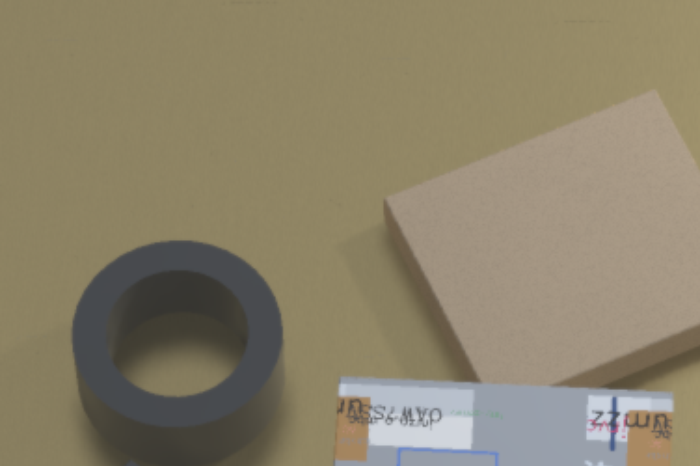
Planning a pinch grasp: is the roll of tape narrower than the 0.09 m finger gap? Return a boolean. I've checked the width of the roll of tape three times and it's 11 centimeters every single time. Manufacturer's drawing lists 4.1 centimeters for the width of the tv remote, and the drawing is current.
false
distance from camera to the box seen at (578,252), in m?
2.84 m
